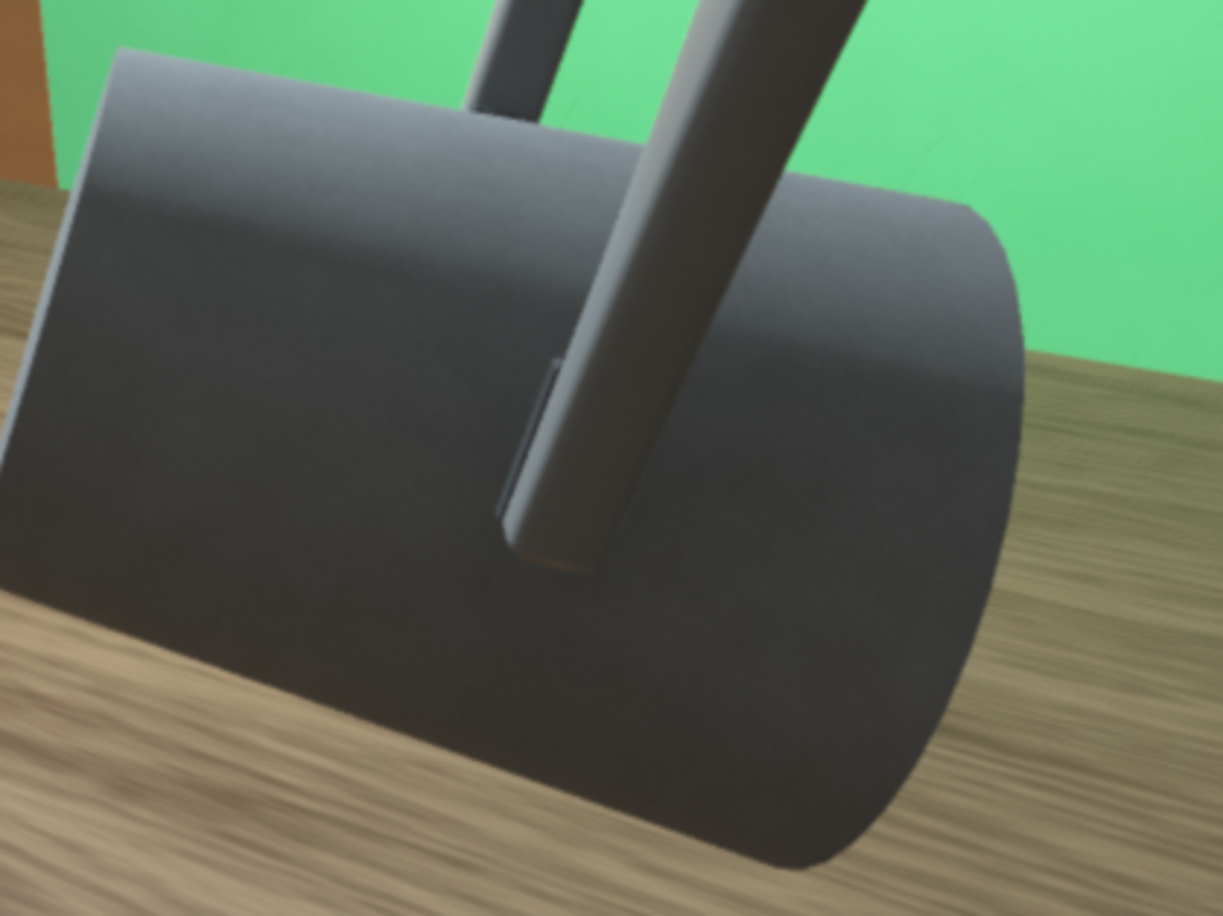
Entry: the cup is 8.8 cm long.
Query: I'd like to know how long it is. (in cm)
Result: 8.8cm.
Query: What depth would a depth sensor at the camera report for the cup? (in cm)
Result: 19cm.
